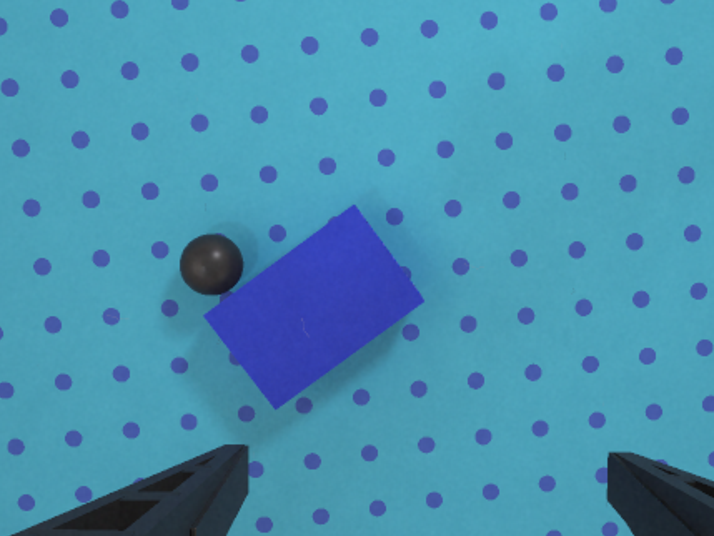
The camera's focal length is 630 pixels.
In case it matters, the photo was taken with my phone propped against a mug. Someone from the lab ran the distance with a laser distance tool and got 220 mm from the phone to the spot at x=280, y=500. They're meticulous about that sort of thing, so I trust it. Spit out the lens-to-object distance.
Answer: That's 220 mm.
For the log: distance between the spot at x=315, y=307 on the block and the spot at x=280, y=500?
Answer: I get 74 mm.
